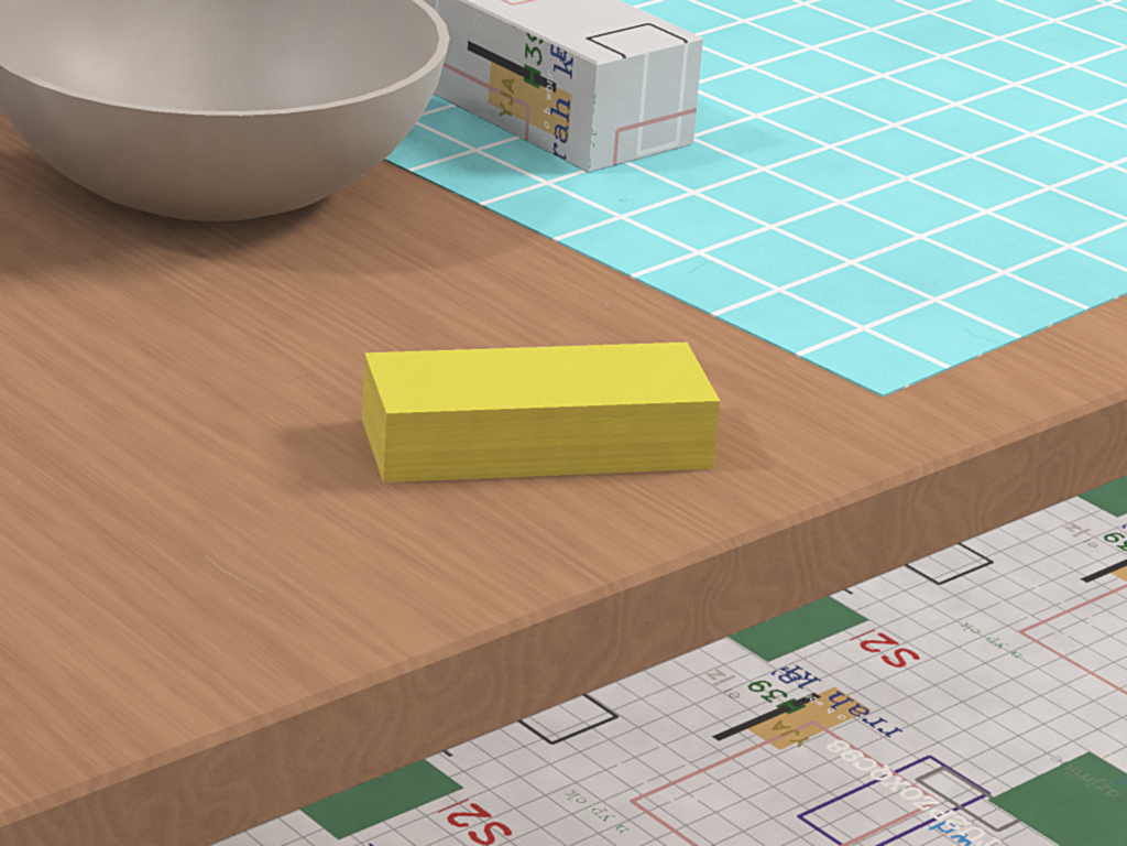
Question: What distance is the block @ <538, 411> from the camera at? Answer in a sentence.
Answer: Measured from the camera, the block @ <538, 411> is 787 mm away.

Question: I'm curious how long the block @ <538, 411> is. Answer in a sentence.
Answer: The overall length of the block @ <538, 411> works out to 91 mm.

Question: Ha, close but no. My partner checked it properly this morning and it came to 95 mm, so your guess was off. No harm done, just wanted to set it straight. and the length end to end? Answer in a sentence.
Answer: The longest visible dimension of the block @ <538, 411> is 95 mm.

